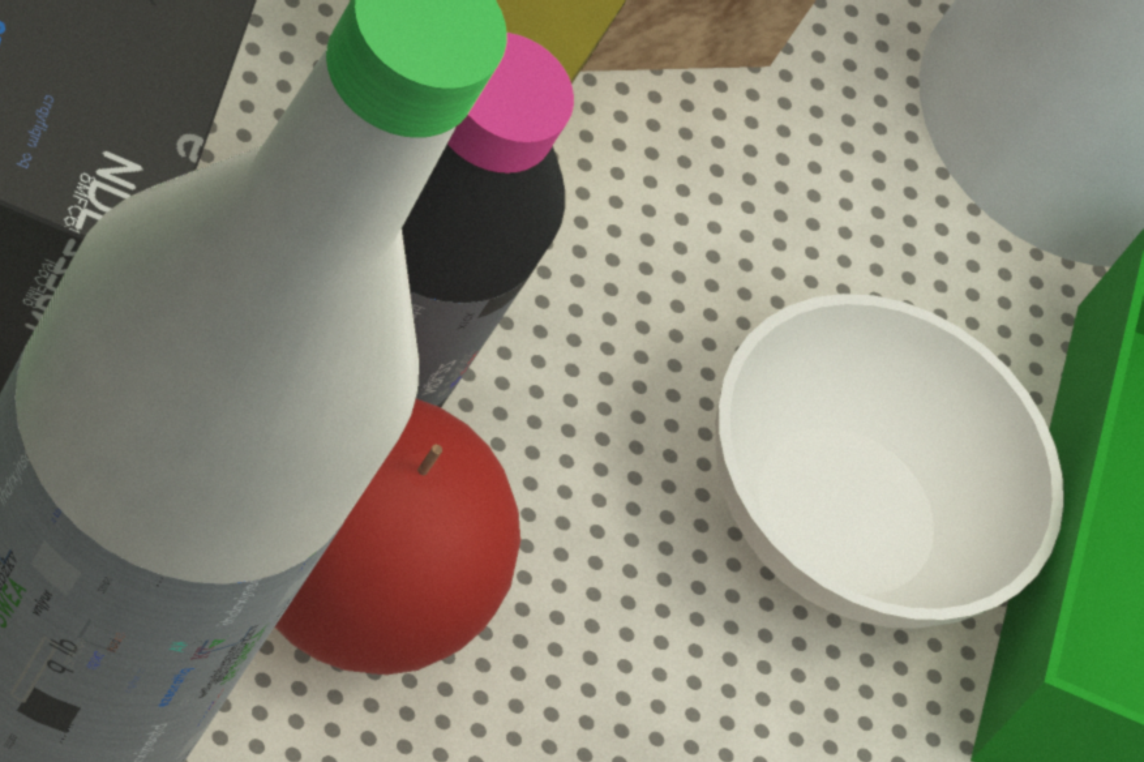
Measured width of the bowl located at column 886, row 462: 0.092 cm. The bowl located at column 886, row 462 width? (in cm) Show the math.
0.092 cm can't be right, so I'll go by the picture.
Depth ≈ 132.5 cm
Edges: (752, 332), (1013, 594)
Span in pixels = √((1013 − 752)² + (594 − 332)²) = 370 px
Focal length ≈ 5360 px
Physical span = depth × span in pixels ÷ focal length = 132.5 × 370 ÷ 5360 = 9.1 cm
